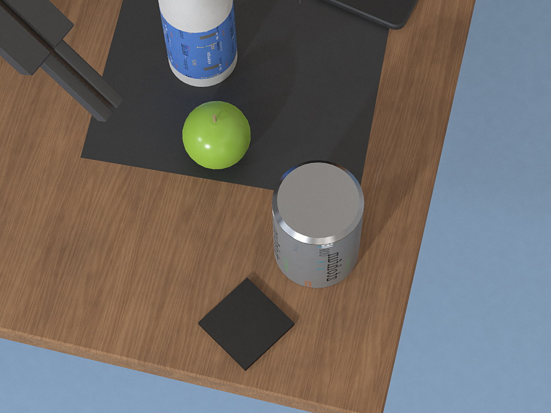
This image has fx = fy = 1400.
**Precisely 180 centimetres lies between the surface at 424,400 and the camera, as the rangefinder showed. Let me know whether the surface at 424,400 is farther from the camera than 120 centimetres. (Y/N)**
Y

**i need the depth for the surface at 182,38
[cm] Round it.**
approx. 122 centimetres

